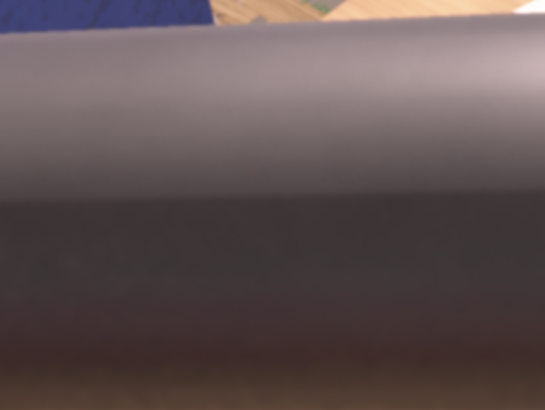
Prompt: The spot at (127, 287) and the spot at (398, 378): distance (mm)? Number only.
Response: 58

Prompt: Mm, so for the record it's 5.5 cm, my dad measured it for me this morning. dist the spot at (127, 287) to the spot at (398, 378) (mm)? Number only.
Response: 55

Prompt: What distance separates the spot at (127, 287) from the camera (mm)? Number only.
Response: 630

